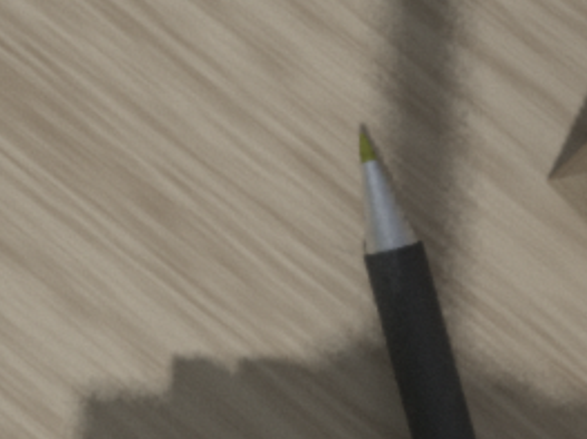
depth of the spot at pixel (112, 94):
8 inches
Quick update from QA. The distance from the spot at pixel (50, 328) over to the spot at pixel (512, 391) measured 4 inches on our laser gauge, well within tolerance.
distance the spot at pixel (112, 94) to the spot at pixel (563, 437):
5 inches
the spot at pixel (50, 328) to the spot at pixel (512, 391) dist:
4 inches
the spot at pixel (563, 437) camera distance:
8 inches
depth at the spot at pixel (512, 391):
8 inches
